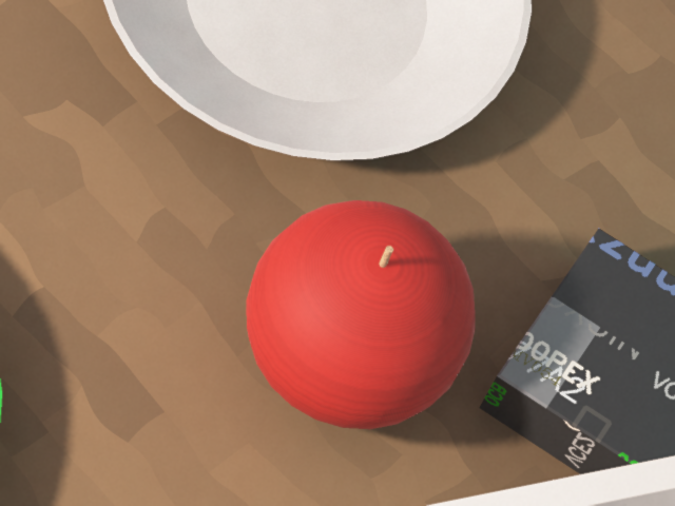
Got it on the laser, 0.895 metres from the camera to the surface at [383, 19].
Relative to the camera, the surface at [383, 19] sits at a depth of 0.895 metres.
